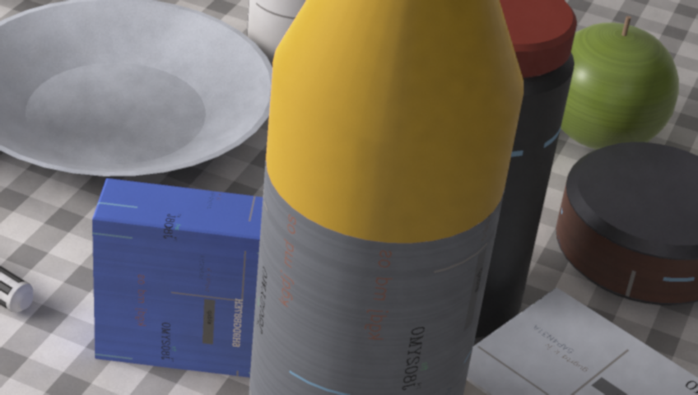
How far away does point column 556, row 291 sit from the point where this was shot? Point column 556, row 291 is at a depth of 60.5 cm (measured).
60.5 cm
